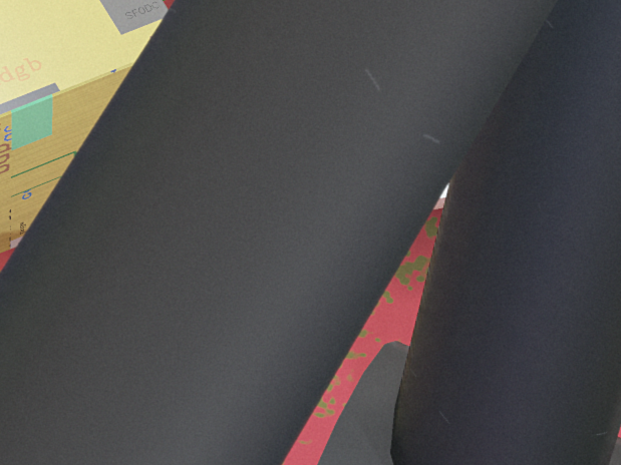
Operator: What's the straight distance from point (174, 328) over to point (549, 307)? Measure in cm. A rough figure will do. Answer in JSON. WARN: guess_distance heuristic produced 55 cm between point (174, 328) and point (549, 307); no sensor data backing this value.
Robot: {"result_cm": 40}
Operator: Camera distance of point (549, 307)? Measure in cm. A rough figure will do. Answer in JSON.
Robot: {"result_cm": 118}
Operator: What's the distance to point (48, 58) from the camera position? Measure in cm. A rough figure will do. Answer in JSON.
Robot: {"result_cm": 148}
